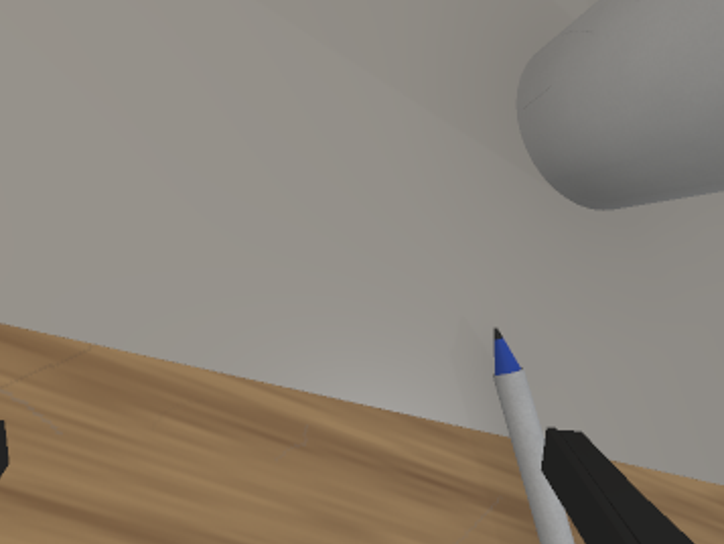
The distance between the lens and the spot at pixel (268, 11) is 16.4 centimetres.
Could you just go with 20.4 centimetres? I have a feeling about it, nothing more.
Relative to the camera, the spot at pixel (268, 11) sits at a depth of 16.4 centimetres.
